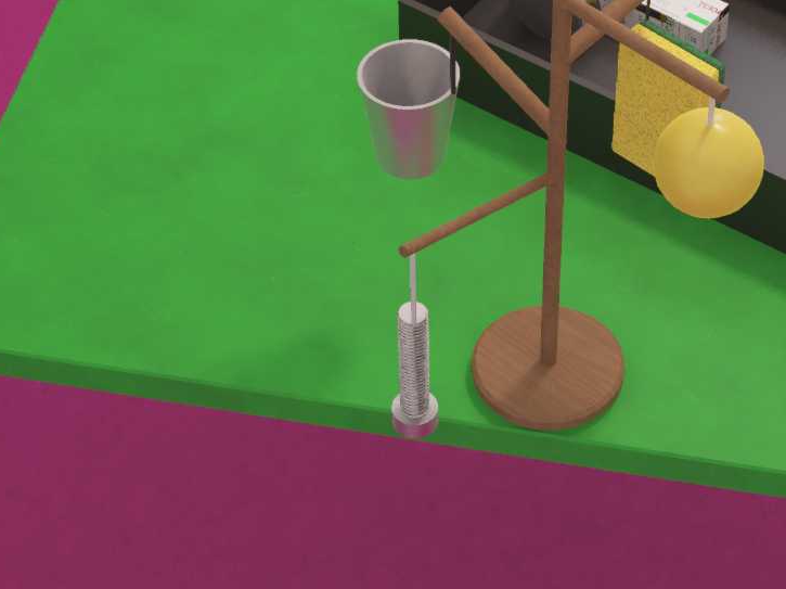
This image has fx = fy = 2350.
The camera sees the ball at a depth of 4.5 ft.
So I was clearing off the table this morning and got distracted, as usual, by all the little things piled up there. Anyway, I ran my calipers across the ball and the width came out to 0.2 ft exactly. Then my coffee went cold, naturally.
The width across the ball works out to 0.2 ft.
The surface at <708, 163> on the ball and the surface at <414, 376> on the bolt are 0.8 ft apart.
